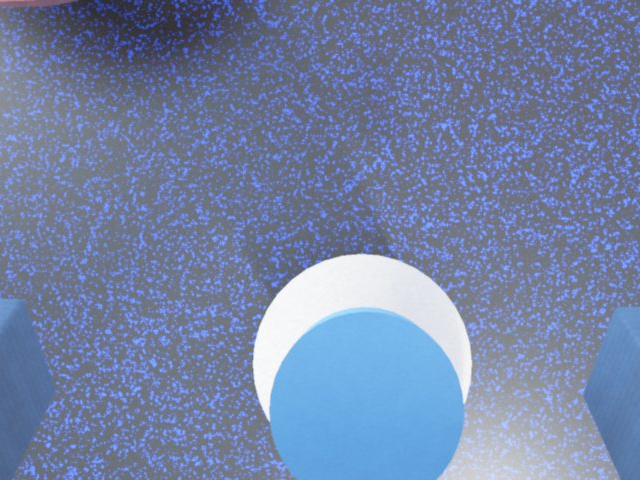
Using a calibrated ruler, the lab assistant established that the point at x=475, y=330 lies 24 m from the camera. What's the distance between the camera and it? That 24 m doesn't fit this picture. I'd estimate 23.9 cm.
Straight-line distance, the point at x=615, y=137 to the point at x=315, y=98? Roughly 12.5 cm.
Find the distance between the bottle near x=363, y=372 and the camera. Roughly 9.1 cm.
